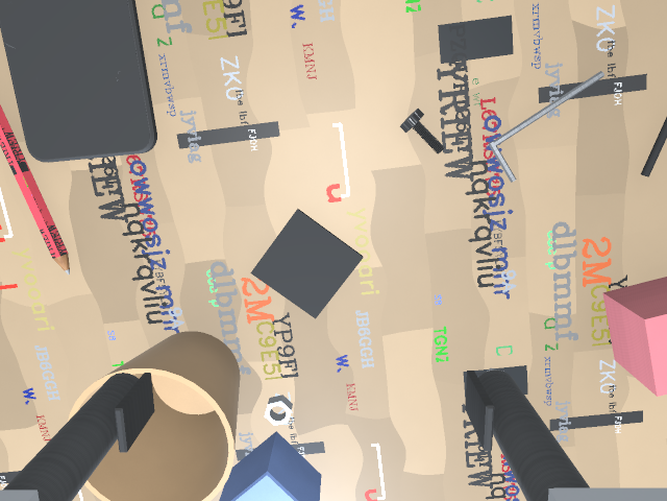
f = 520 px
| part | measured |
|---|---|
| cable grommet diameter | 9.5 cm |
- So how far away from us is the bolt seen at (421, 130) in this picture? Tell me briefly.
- Somewhere near 29.4 cm.
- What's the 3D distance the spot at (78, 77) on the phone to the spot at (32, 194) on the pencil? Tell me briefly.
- Approximately 7.4 cm.
